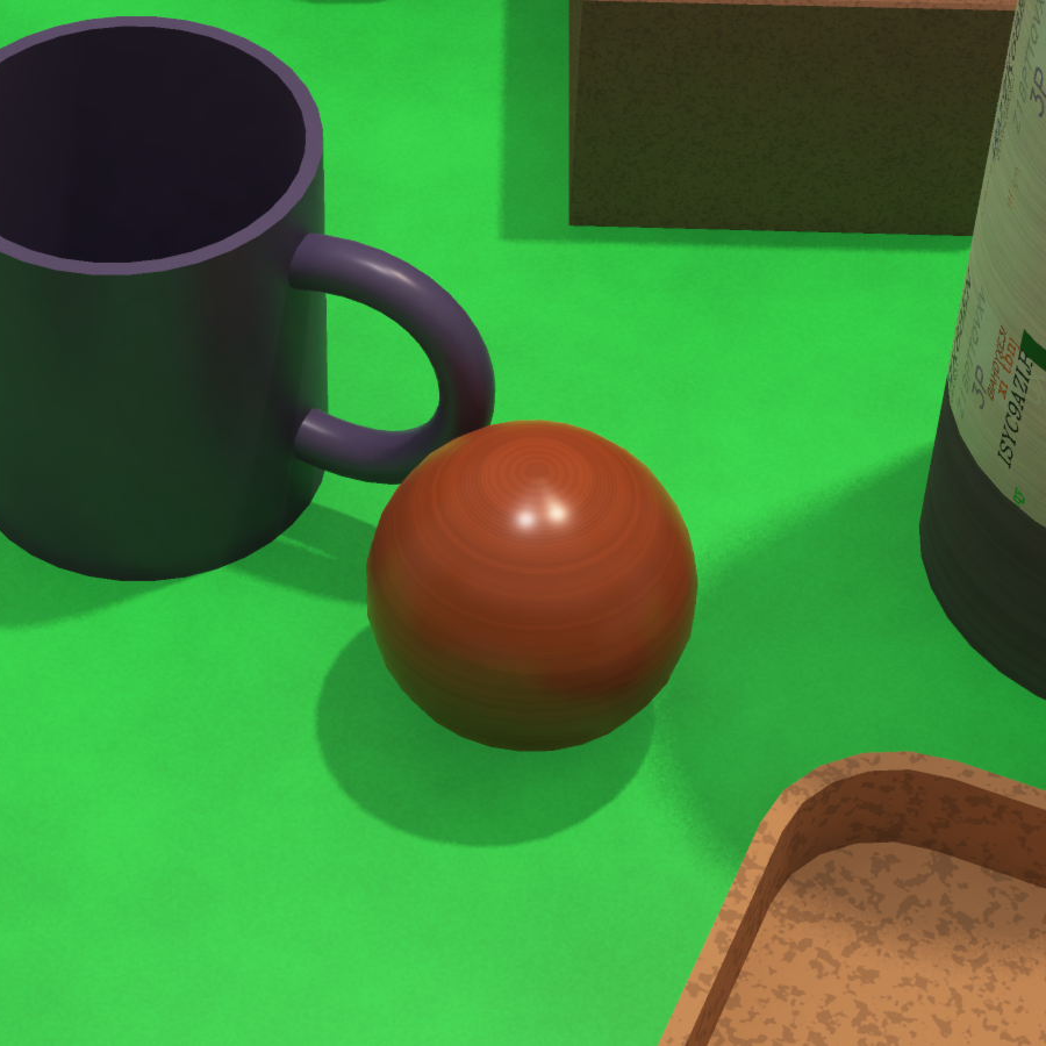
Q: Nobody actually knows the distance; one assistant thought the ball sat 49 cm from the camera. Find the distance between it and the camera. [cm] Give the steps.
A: Real size ≈ 5.6 cm
Opposite edges: (382, 511), (678, 660)
Apparent size = √((678 - 382)² + (660 - 511)²) = 331 px
Focal length ≈ 3070 px
Distance = focal length × real size / apparent size = 3070 × 5.6 / 331 = 51.9 cm
